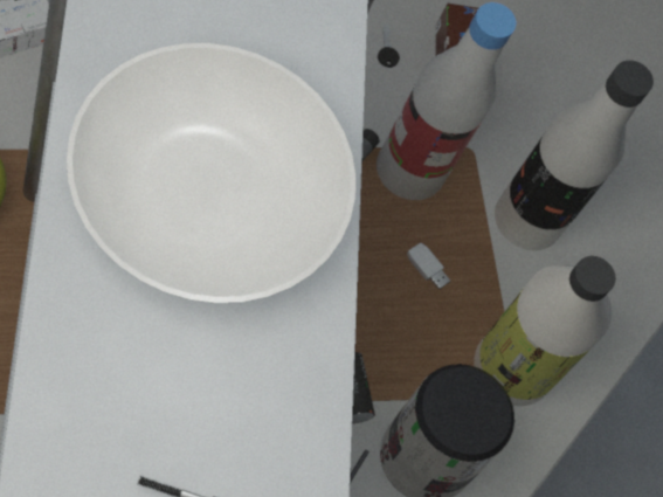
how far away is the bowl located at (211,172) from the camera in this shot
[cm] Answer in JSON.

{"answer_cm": 95.4}

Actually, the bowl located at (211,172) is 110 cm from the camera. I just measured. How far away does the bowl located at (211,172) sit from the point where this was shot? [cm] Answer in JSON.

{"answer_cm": 110}

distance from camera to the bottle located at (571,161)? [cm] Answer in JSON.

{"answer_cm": 148.3}

